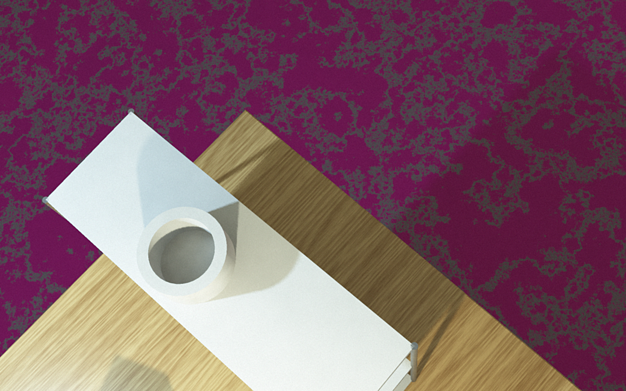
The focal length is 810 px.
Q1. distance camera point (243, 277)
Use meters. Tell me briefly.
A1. The range from the camera to point (243, 277) is 0.929m.

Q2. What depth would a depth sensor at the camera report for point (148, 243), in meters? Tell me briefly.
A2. The camera is separated from point (148, 243) by 0.905m.

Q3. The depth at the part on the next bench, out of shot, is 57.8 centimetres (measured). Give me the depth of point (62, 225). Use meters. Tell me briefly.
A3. The z-distance from the camera to point (62, 225) is 2.36m.

